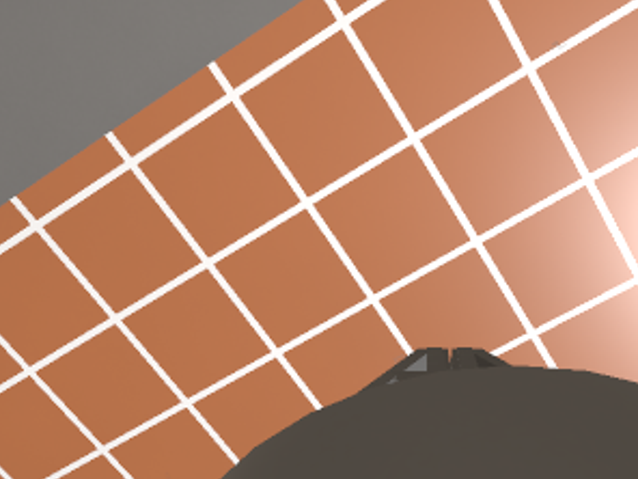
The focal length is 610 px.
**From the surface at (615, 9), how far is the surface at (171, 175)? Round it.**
around 9 cm

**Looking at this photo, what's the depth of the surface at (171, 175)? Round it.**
around 12 cm

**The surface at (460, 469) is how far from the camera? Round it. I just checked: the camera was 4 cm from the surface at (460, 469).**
4 cm

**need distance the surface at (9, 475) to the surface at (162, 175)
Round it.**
around 8 cm

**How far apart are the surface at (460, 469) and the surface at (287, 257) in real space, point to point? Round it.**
around 8 cm

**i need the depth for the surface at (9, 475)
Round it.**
around 15 cm

